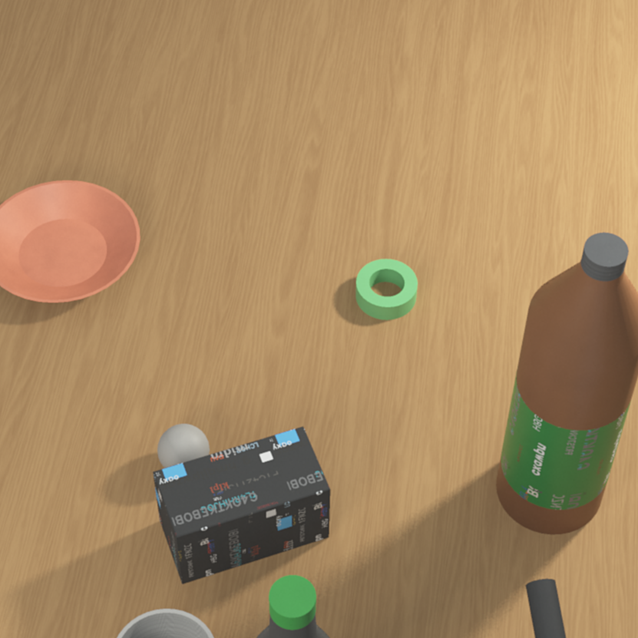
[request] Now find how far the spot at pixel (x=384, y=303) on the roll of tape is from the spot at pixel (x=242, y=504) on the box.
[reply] 27.3 cm
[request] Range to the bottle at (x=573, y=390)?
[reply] 114.5 cm
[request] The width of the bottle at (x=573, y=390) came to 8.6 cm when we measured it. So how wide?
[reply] 8.6 cm
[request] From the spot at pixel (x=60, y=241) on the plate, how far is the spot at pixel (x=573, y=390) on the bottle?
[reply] 55.5 cm
